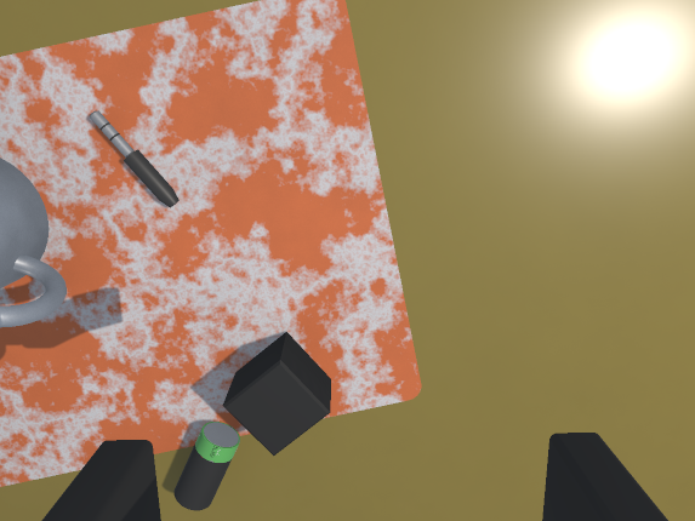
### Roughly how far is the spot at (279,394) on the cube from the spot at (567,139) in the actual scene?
Around 228 mm.

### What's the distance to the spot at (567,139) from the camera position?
Around 309 mm.

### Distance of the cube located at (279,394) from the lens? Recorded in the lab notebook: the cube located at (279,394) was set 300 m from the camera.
Roughly 298 mm. The 300 m figure must have the wrong number or unit.

